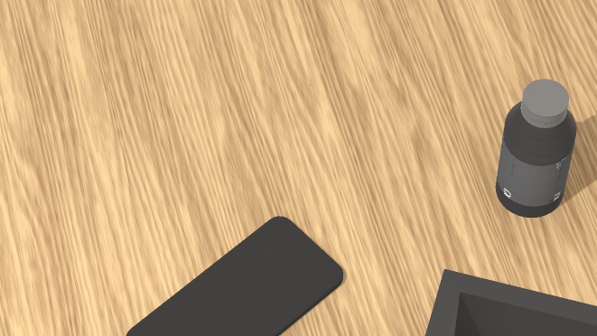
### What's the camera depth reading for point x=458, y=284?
Approximately 1.084 meters.

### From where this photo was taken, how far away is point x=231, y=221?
Approximately 1.2 meters.

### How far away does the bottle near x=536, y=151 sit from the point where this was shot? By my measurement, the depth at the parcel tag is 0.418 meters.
Approximately 1.132 meters.

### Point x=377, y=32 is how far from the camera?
Approximately 1.287 meters.

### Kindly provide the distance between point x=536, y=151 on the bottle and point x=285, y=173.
Approximately 0.187 meters.

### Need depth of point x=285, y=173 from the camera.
Approximately 1.22 meters.

